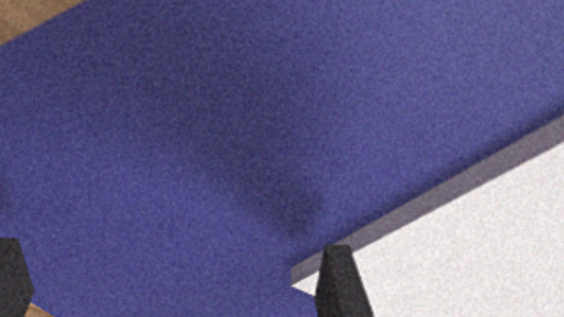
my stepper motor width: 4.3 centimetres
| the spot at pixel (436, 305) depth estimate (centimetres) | 14.3 |
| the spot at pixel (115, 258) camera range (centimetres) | 13.6 |
